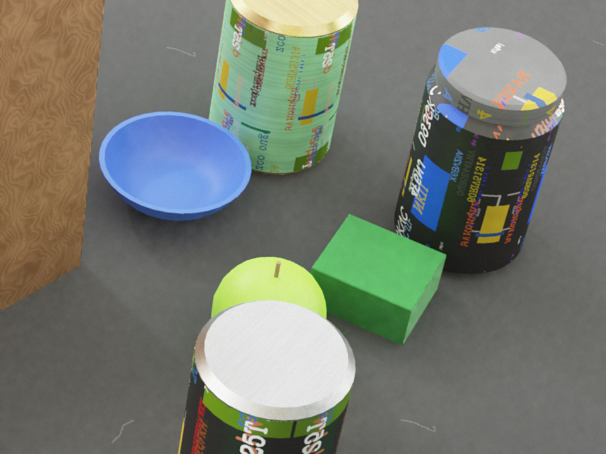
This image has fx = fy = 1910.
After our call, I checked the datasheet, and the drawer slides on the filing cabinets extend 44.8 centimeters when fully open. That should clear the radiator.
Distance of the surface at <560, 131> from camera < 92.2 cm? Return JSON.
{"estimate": false}

